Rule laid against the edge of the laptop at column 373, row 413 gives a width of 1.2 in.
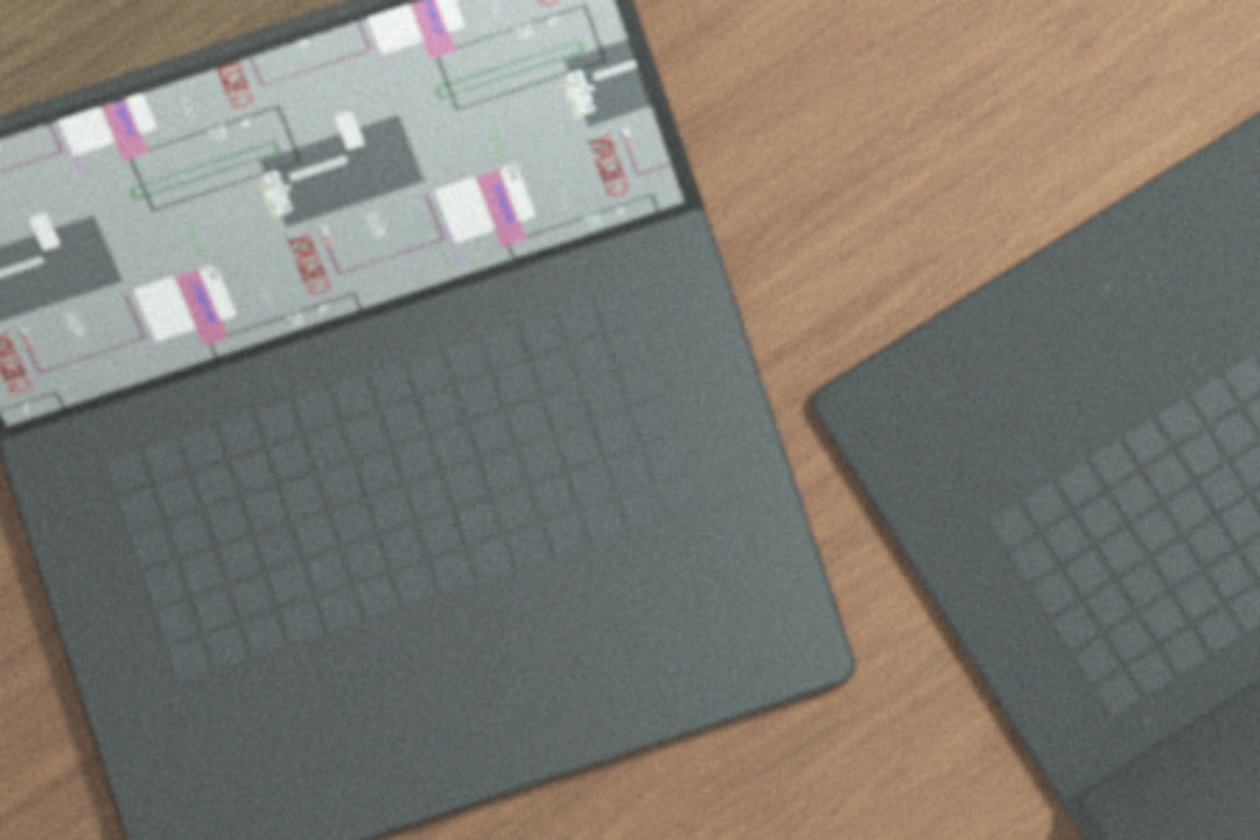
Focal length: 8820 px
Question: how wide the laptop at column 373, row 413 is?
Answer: Roughly 1.2 ft. The 1.2 in figure must have the wrong number or unit.

